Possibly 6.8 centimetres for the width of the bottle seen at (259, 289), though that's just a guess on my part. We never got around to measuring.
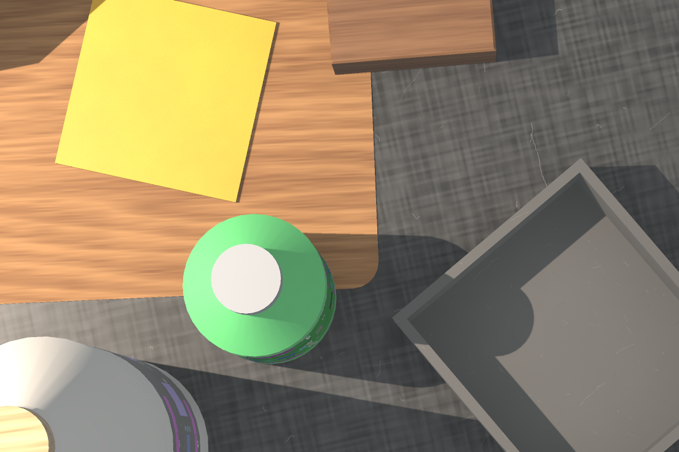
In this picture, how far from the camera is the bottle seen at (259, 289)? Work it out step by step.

Physical span ≈ 6.2 cm
Edges: (229, 351), (292, 225)
Span in pixels = √((292 - 229)² + (351 - 225)²) = 141 px
Focal length ≈ 2750 px
Distance from the camera = focal length · physical span / span in pixels = 2750 · 6.2 / 141 = 120.9 cm
